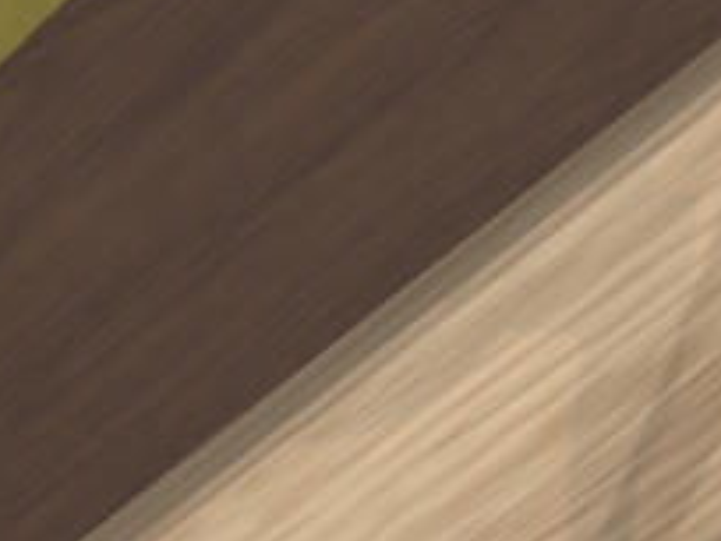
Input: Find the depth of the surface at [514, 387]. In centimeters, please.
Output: Approximately 12.9 centimeters
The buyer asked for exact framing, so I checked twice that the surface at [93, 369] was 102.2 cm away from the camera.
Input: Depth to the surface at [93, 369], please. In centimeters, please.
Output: 102.2 centimeters
